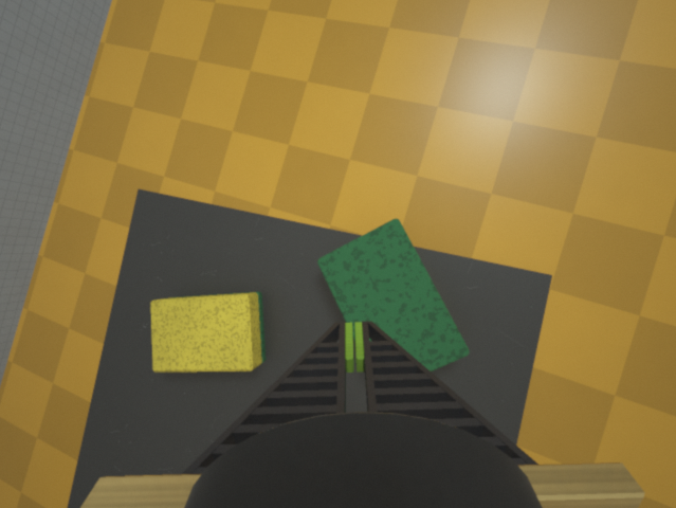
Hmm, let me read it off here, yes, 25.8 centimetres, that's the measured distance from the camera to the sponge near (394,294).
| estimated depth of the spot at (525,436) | 26.4 centimetres |
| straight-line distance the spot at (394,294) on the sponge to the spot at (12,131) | 78.9 centimetres |
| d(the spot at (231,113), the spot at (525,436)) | 39.9 centimetres |
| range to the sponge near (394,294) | 25.8 centimetres |
